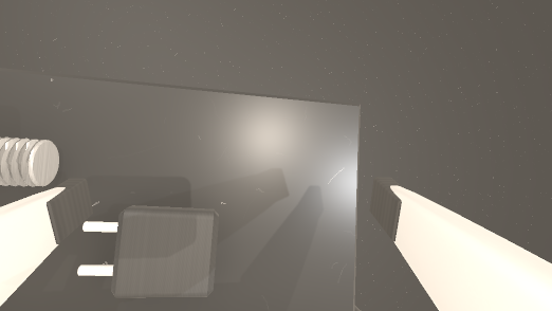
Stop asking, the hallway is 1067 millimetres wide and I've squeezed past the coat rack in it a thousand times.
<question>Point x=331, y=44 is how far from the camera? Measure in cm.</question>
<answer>86 centimeters</answer>
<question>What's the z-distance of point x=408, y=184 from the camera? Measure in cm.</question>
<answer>89.8 centimeters</answer>
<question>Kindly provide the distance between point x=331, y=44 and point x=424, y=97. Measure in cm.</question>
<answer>35.5 centimeters</answer>
